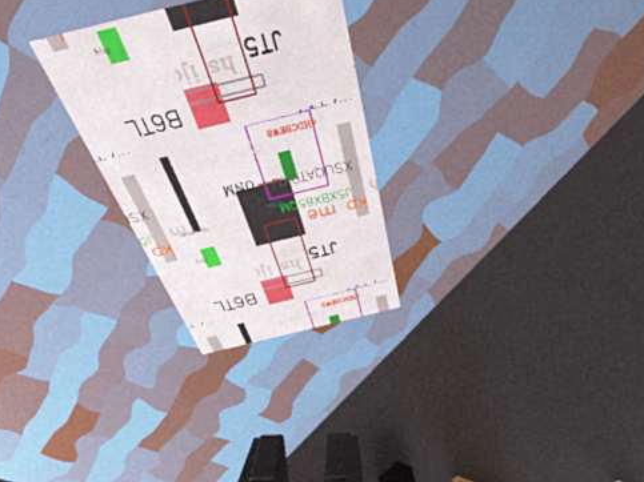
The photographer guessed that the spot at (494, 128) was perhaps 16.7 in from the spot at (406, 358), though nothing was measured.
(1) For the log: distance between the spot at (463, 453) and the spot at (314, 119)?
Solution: roughly 82.7 in
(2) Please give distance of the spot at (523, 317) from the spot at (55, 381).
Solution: Roughly 61 in.
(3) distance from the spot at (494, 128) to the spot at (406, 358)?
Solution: Just about 56.6 in.
